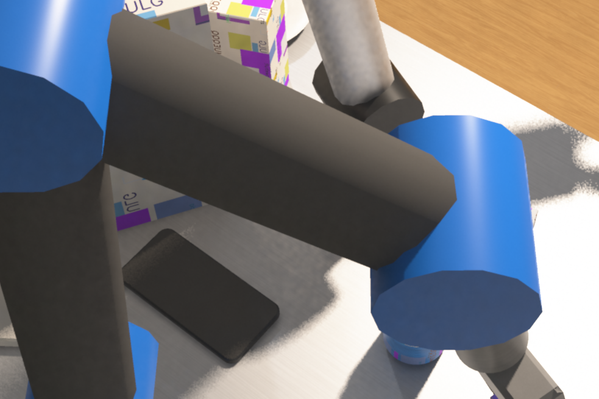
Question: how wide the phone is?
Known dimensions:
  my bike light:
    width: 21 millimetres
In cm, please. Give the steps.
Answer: Distance from the camera ≈ 113.4 cm
Opposite edges: (176, 324), (221, 264)
Size in pixels = √((221 - 176)² + (324 - 264)²) = 75 px
Focal length ≈ 1160 px
Real size = distance from the camera · size in pixels / focal length = 113.4 · 75 / 1160 = 7.3 cm
